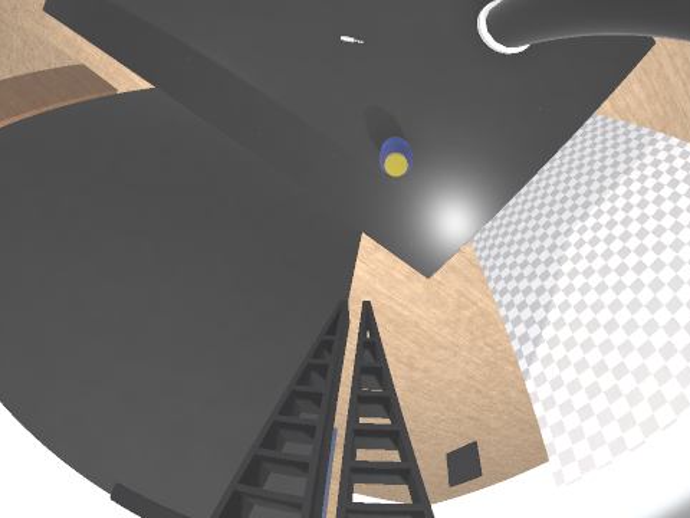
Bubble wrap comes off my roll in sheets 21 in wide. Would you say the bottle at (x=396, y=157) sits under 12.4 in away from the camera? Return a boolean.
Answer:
False
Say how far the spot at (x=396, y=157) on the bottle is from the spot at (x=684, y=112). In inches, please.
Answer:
80.4 in
